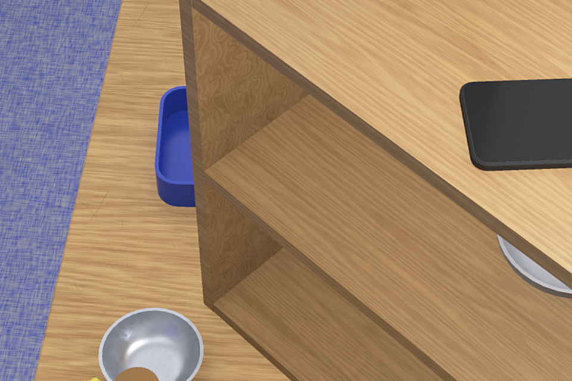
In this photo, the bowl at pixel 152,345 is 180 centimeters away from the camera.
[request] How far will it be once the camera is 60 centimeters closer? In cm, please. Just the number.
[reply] 120
